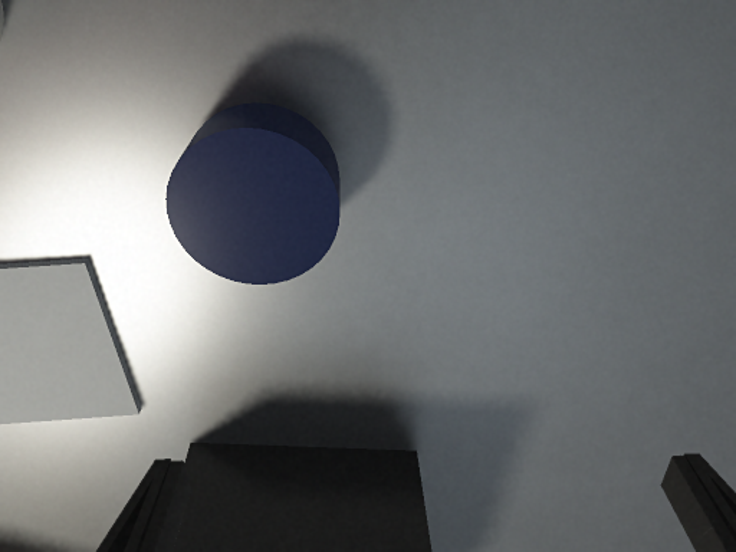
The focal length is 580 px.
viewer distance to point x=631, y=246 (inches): 9.6
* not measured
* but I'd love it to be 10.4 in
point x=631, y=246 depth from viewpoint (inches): 9.6
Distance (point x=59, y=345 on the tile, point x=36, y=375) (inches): 0.9
